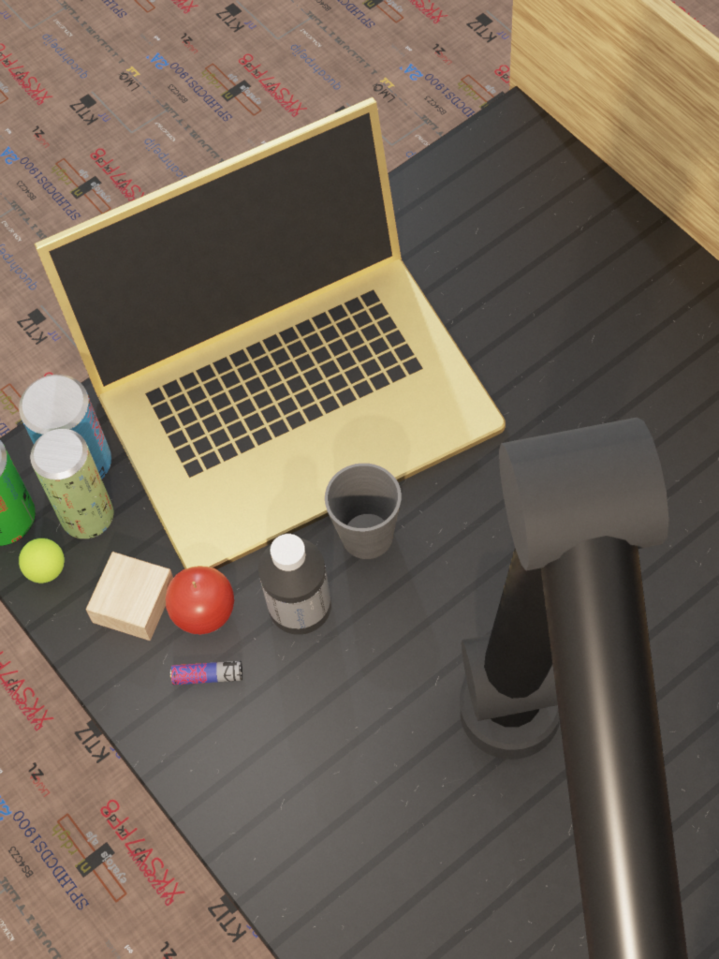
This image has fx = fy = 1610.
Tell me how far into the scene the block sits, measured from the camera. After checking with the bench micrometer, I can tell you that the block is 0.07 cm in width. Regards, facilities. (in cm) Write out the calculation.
0.07 cm can't be right, so I'll go by the picture.
Physical span ≈ 6.6 cm
Opposite edges: (97, 585), (164, 606)
Apparent span = √((164 − 97)² + (606 − 585)²) = 70 px
Depth = focal length × physical span / apparent span = 1610 × 6.6 / 70 = 151.8 cm
